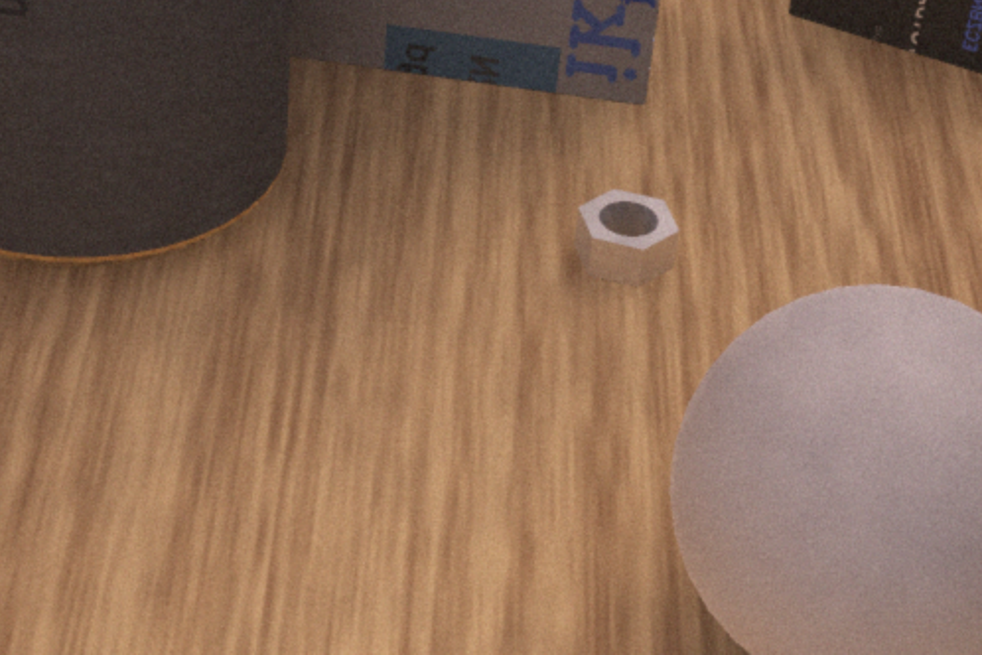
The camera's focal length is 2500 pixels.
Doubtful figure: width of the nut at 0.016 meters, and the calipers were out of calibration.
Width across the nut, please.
Approximately 0.018 meters.
